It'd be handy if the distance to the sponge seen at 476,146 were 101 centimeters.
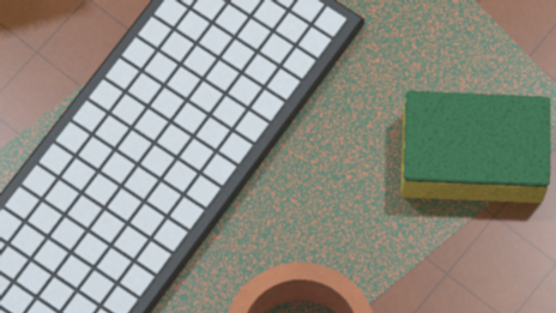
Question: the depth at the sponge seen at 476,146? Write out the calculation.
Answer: Real span ≈ 9.9 cm
Opposite edges: (403, 143), (549, 149)
Span in the image = √((549 - 403)² + (149 - 143)²) = 146 px
Focal length ≈ 2100 px
Depth = focal length · real span / span in the image = 2100 · 9.9 / 146 = 142.4 cm
